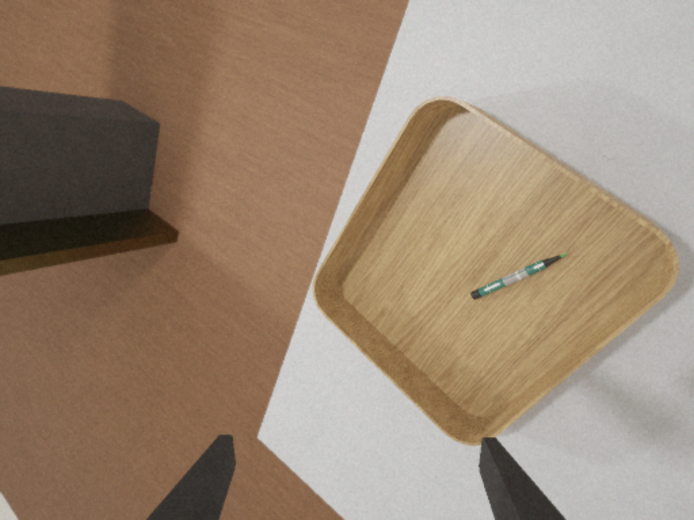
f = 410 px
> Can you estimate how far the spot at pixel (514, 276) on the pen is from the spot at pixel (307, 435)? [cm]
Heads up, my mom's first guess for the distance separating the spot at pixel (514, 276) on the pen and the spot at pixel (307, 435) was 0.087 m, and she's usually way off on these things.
38.5 centimetres
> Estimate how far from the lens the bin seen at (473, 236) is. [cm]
40.4 centimetres
